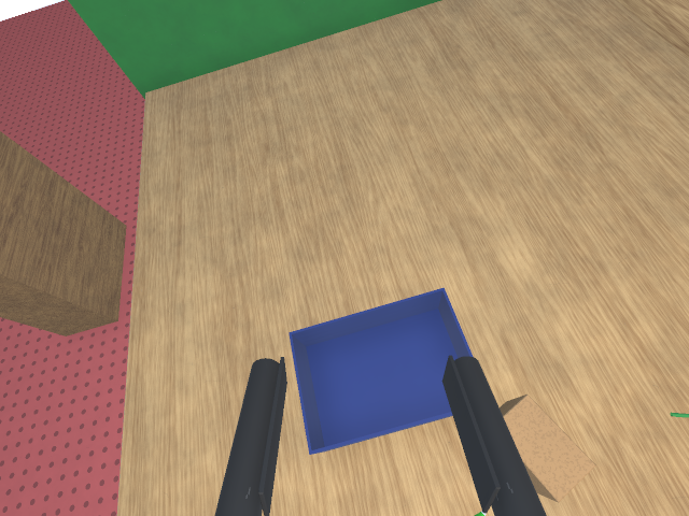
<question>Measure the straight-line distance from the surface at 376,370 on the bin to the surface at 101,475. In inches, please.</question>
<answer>58.2 inches</answer>
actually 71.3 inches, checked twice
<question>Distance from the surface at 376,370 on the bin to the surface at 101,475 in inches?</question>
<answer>71.3 inches</answer>
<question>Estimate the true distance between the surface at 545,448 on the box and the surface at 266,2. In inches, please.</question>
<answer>42.1 inches</answer>
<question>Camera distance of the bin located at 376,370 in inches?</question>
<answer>21.4 inches</answer>
